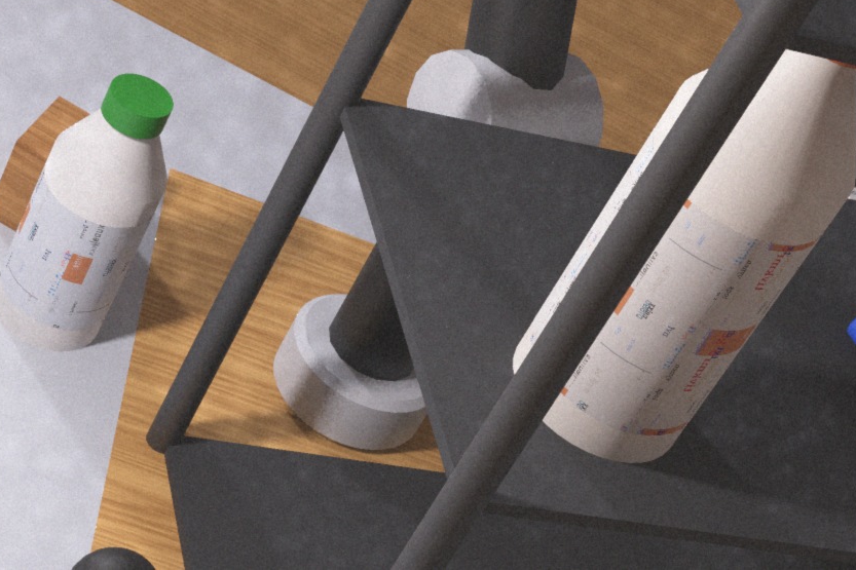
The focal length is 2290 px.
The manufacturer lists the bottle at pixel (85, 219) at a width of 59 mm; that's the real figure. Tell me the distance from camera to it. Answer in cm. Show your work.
True size ≈ 5.9 cm, as given
Endpoints: (36, 186), (142, 235)
Size in pixels = √((142 − 36)² + (235 − 186)²) = 117 px
Depth = focal length × true size / size in pixels = 2290 × 5.9 / 117 = 115.5 cm
